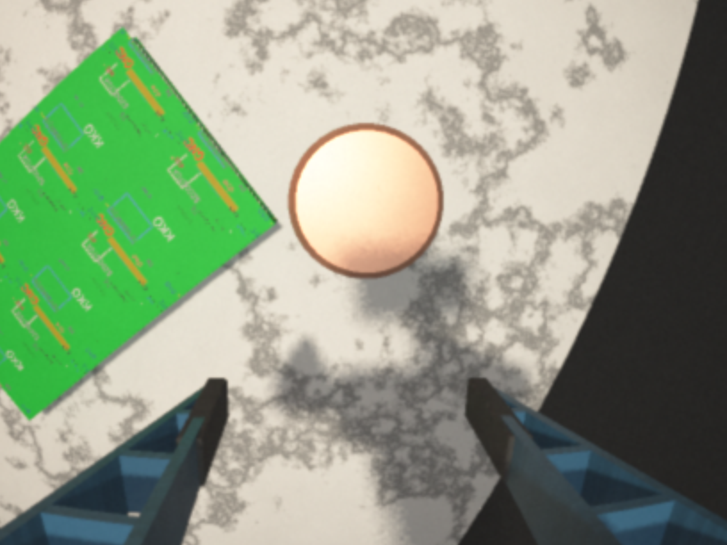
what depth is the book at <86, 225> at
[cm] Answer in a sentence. Along the camera's viewing axis, the book at <86, 225> is 31.7cm out.
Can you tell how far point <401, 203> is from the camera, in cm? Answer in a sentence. The camera is separated from point <401, 203> by 25.2cm.
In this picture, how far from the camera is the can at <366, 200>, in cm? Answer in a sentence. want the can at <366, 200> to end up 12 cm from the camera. In camera coordinates, the can at <366, 200> has a depth of 25cm.
